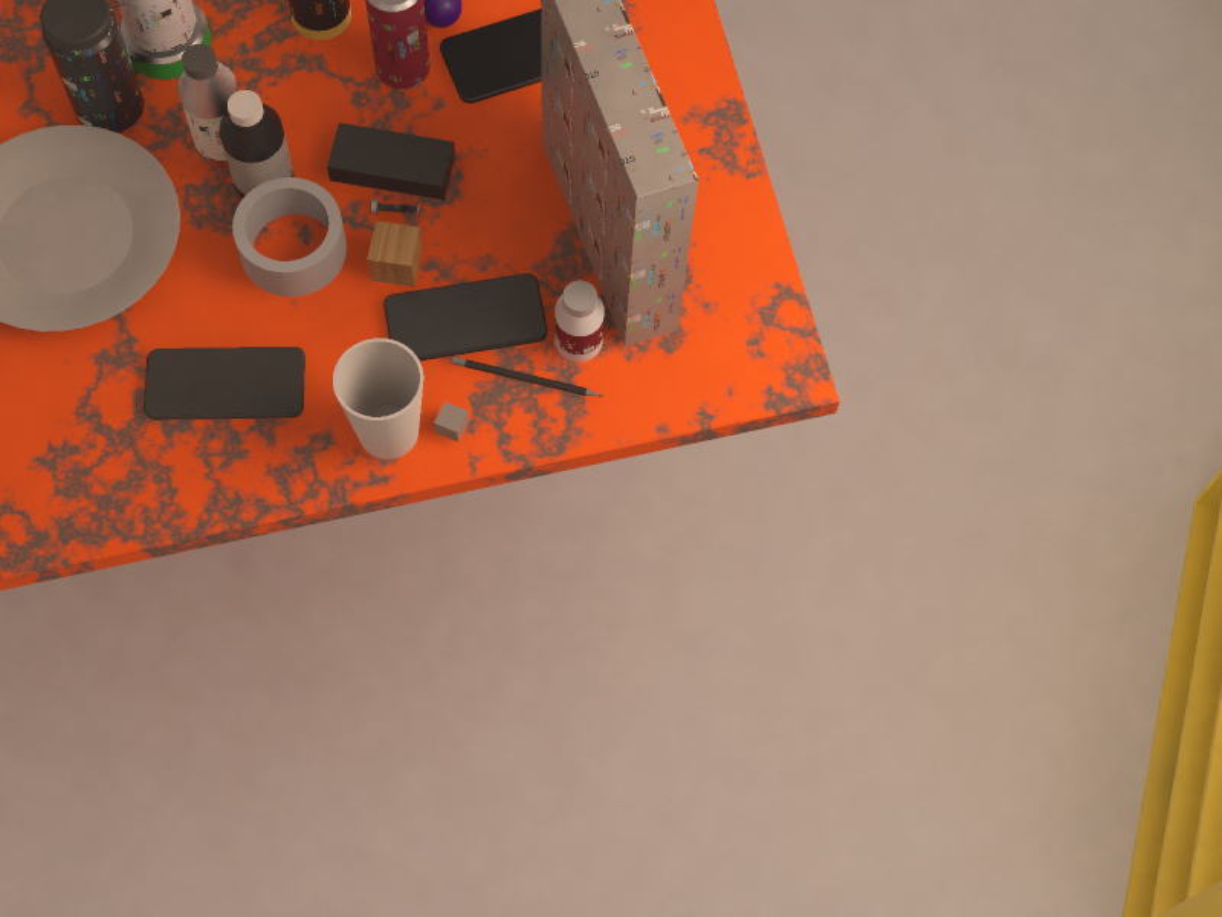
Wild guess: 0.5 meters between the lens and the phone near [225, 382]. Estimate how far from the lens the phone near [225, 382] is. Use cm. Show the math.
Real size ≈ 14.2 cm
Opposite edges: (145, 384), (304, 382)
Size in the image = √((304 - 145)² + (384 - 382)²) = 159 px
Focal length ≈ 1920 px
Distance from the camera = focal length × real size / size in the image = 1920 × 14.2 / 159 = 171.5 cm
